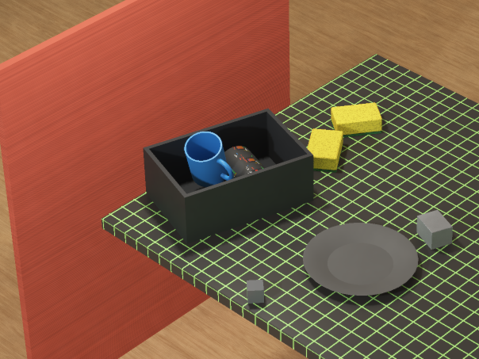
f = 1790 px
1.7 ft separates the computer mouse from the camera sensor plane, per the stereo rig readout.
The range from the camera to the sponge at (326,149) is 13 ft.
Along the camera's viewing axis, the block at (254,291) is 12 ft out.
